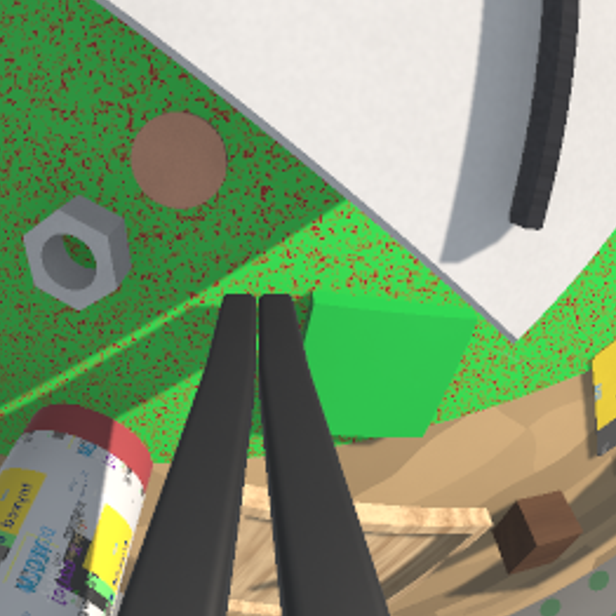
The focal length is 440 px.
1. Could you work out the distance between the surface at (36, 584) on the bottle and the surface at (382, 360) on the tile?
118 millimeters.
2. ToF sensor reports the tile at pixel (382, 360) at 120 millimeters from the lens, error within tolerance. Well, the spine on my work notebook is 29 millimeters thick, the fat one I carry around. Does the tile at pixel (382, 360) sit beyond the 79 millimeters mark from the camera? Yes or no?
Yes.
